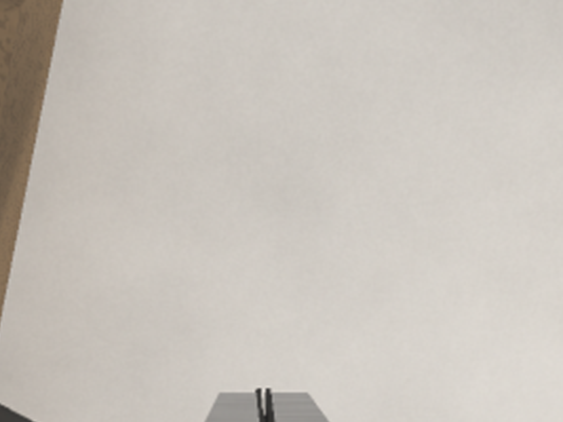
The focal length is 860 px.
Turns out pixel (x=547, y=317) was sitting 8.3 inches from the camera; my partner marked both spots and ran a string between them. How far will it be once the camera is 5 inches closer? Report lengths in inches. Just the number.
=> 3.3
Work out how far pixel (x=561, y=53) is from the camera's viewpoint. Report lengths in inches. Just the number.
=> 7.1
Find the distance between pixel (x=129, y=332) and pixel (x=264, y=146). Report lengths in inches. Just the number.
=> 2.2
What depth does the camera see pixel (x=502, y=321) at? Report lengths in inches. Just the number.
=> 8.3
